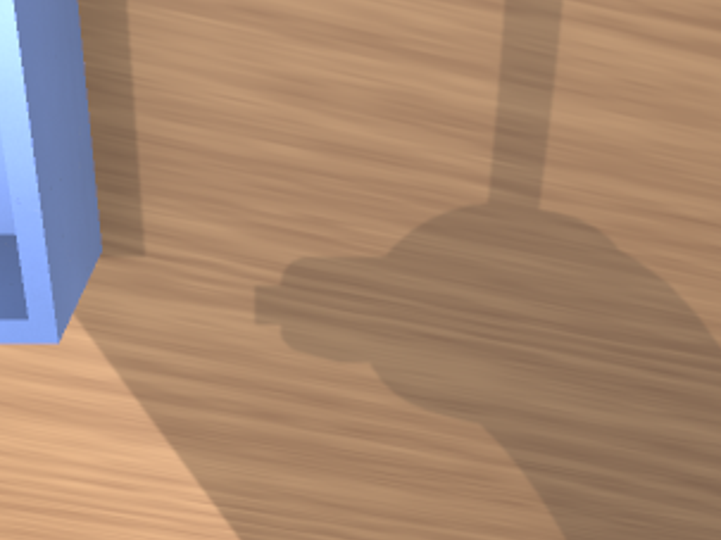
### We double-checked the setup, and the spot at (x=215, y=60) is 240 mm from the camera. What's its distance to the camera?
240 mm

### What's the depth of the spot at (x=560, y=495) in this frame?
312 mm

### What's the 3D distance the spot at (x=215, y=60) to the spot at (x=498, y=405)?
149 mm

